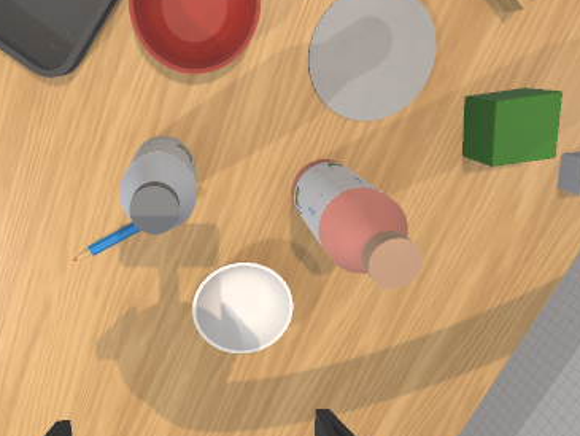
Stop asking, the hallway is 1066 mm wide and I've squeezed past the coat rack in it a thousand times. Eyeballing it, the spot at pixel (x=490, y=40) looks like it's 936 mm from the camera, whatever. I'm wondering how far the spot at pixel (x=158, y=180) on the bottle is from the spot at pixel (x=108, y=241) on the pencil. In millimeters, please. 140
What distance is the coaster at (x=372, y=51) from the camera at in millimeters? 442
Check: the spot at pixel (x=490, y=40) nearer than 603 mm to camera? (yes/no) yes
